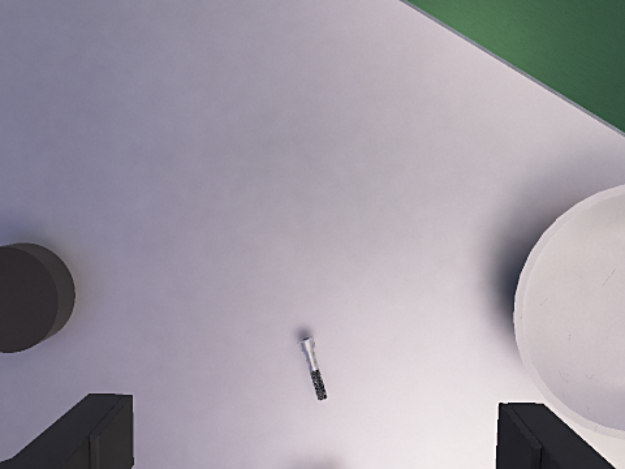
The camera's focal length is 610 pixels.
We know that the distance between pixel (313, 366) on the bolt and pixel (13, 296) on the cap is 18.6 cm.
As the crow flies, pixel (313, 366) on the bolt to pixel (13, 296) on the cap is 18.6 cm.
